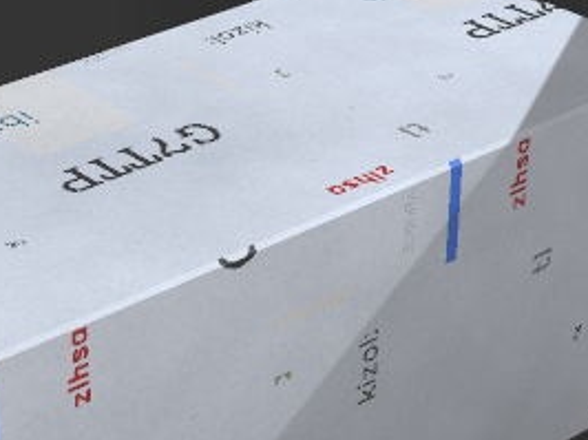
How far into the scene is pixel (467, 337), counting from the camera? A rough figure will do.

13in

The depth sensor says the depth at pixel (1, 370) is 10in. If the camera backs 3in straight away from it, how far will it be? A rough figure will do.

13in

